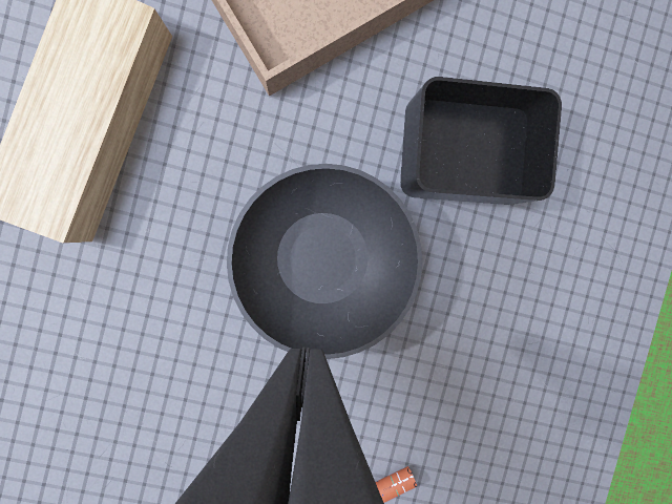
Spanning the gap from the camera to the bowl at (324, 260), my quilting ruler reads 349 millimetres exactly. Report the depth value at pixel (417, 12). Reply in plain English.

351 millimetres from the camera.

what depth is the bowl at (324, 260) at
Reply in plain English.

You said it's 349 millimetres.

